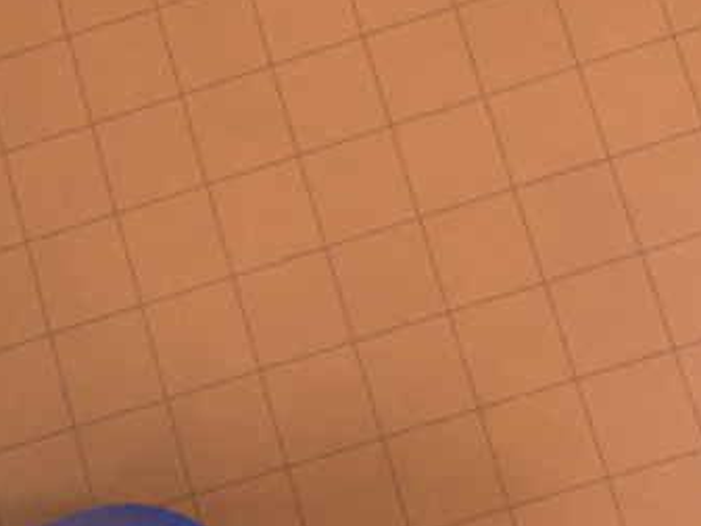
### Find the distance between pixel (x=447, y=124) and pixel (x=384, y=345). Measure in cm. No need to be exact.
About 3 cm.

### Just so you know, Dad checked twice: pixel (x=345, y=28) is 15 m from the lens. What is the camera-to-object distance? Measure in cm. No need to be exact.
I think there's been a mix-up: it looks like 15 cm, not 15 m.

